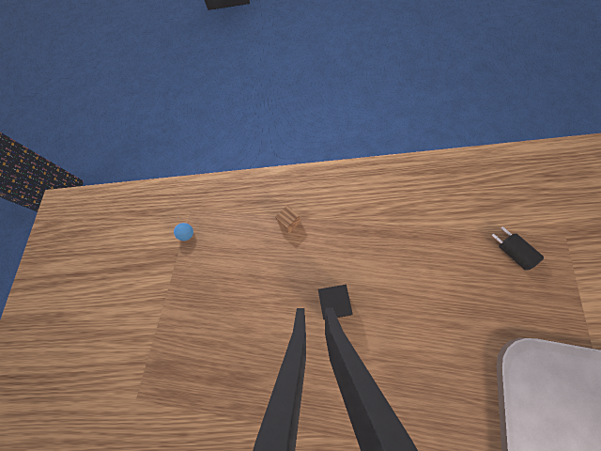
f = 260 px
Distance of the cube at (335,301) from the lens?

roughly 0.357 meters

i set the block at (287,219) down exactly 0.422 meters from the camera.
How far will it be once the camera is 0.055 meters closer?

0.367 meters

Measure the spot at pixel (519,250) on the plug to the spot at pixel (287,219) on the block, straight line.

roughly 0.341 meters

